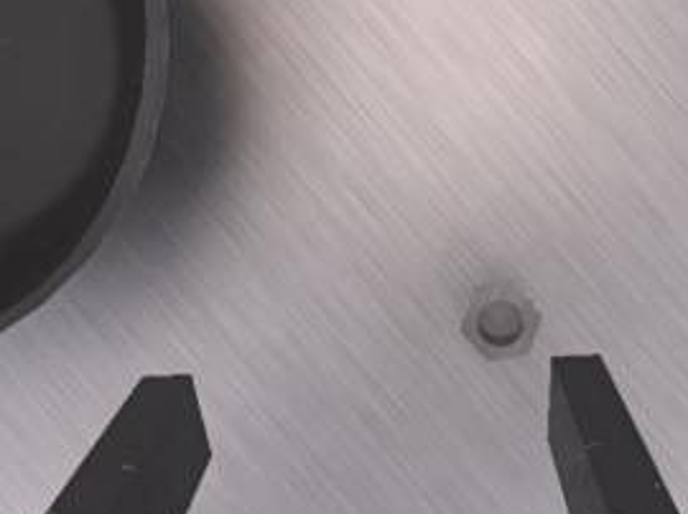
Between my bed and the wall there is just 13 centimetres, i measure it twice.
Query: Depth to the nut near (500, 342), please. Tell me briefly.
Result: Roughly 12.4 centimetres.
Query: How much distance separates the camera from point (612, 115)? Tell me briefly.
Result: Depth: 11.6 centimetres.
